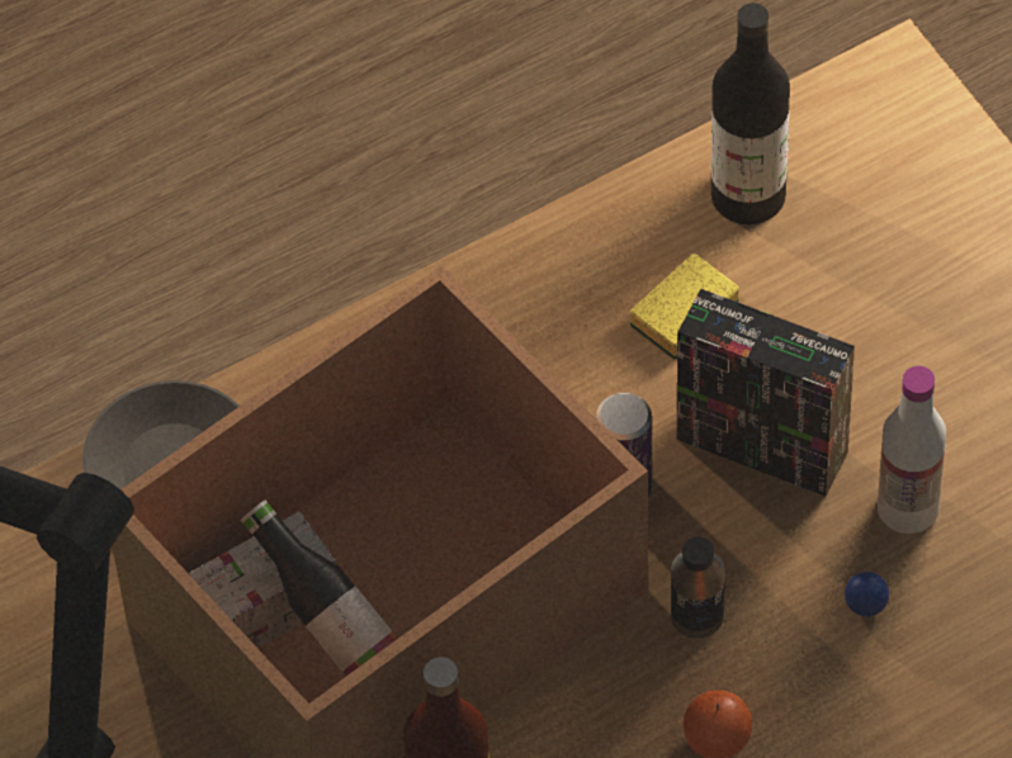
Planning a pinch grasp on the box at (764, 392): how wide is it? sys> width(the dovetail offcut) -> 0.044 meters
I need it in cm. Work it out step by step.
Distance: about 462.8 cm
Edges: (677, 360), (848, 424)
Apparent size = sqrt((848 - 677)^2 + (424 - 360)^2) = 183 px
Focal length: about 4860 px
Real size = distance * apparent size / focal length = 462.8 * 183 / 4860 = 17.4 cm
